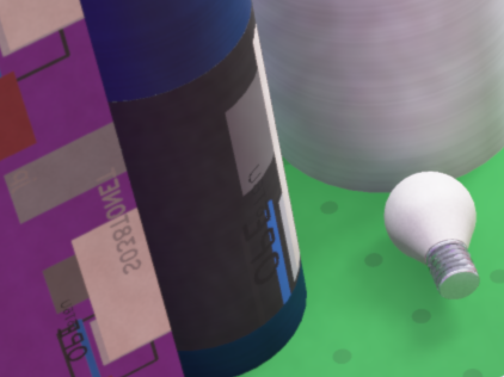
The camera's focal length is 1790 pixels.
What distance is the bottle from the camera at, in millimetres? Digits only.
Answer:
418
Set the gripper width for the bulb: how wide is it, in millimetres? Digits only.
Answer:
23
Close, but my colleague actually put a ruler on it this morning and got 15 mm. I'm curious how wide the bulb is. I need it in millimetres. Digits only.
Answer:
15
